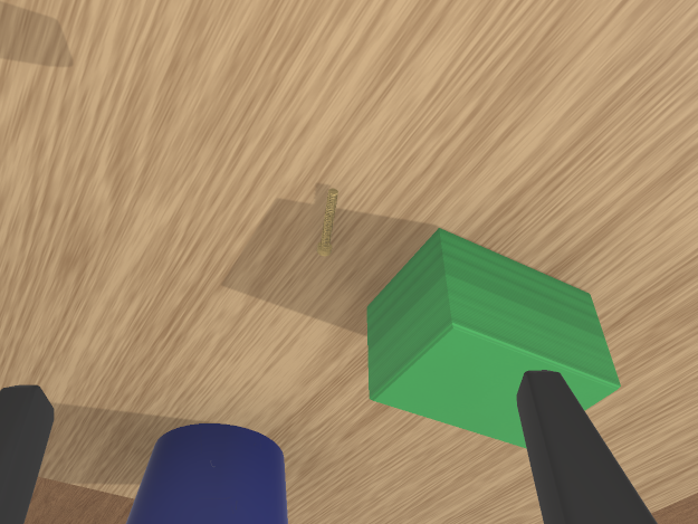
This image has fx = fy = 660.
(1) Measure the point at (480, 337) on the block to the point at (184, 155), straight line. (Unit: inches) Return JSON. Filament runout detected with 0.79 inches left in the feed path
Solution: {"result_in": 3.8}
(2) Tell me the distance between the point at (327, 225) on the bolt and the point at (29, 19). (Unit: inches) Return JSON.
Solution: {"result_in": 3.7}
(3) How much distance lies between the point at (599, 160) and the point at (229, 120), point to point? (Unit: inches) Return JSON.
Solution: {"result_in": 4}
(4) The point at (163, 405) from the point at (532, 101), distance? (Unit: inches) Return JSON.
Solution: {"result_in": 7.6}
